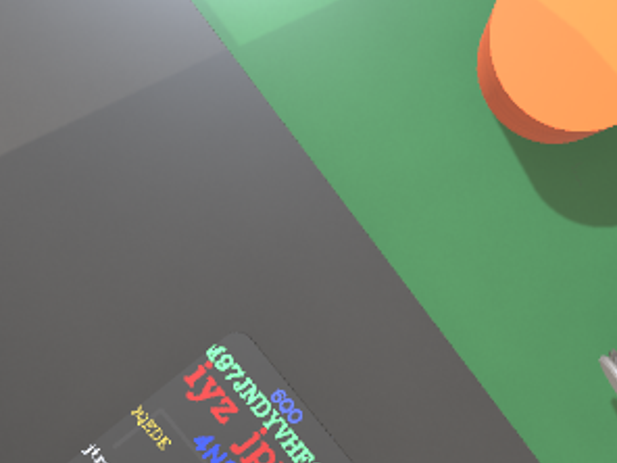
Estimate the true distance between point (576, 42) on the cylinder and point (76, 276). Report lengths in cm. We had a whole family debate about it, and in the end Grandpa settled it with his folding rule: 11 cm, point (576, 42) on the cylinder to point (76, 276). 11 cm.
